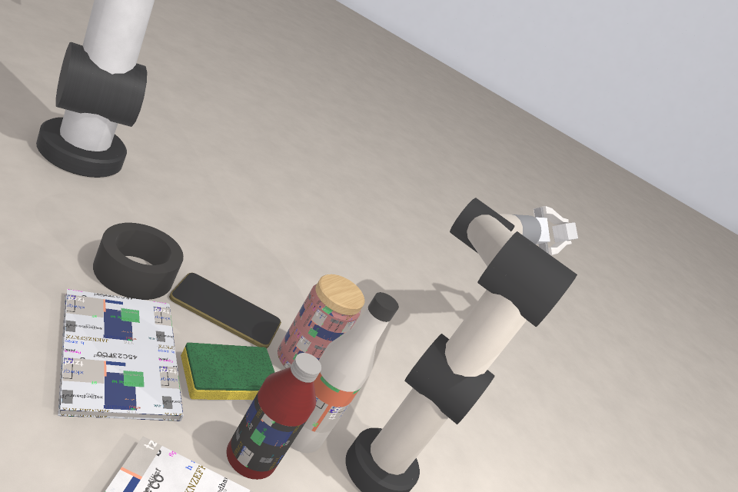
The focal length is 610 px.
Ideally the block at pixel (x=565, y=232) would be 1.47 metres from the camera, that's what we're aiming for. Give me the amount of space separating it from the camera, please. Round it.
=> 1.12 metres.
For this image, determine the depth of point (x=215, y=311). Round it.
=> It's about 0.88 metres away.
